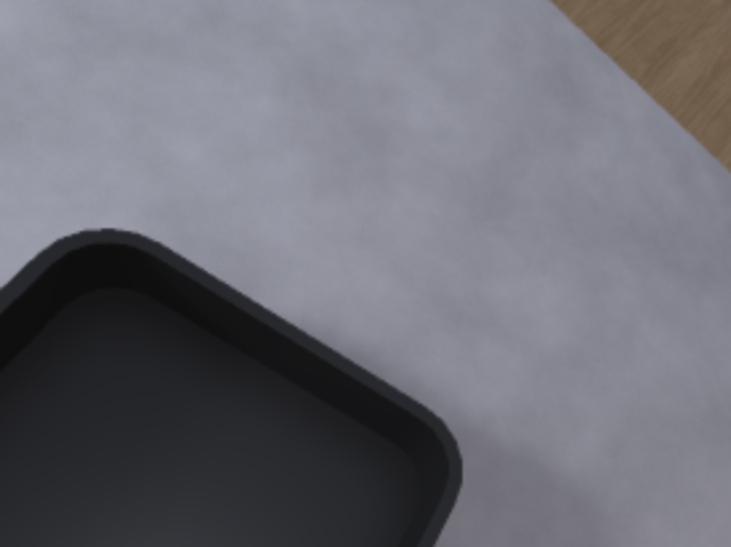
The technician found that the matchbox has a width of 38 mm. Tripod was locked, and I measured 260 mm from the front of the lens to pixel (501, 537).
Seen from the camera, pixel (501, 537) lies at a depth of 260 mm.
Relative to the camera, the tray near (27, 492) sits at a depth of 234 mm.
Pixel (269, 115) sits 323 mm from the camera.
